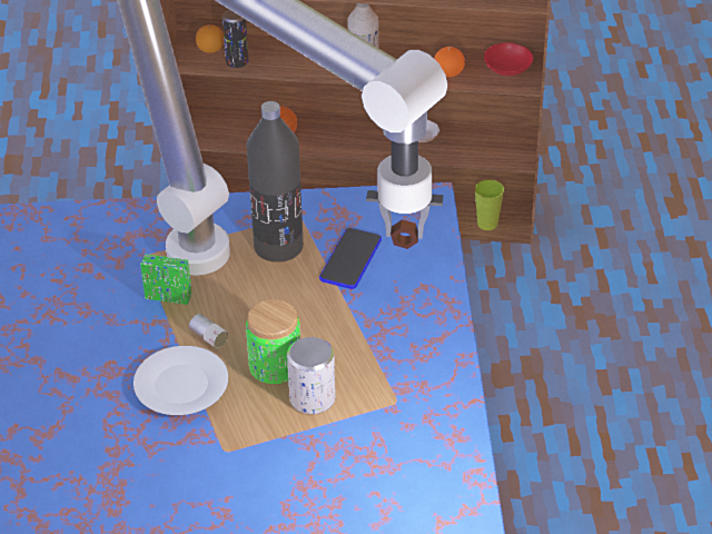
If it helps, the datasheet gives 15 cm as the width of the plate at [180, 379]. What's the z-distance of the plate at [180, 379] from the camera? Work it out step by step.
Real size ≈ 15.0 cm, as given
Edge pixels: (134, 380), (227, 380)
Apparent size = 227 - 134 = 93 px
Focal length ≈ 1790 px
Distance from the camera = focal length · real size / apparent size = 1790 · 15.0 / 93 = 288.7 cm
